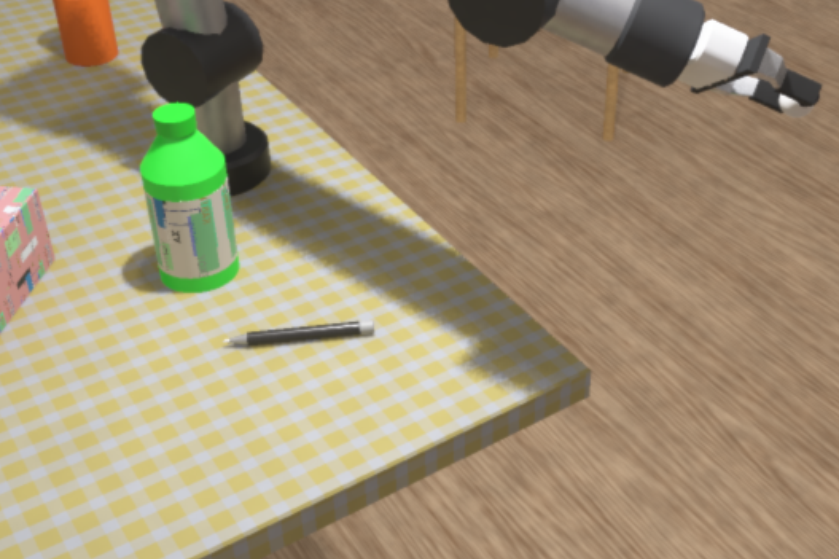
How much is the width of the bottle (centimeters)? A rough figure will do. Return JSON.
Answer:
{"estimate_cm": 6}
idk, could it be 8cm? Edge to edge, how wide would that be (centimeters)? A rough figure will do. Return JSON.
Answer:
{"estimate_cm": 6}
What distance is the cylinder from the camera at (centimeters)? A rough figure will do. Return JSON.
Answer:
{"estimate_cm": 120}
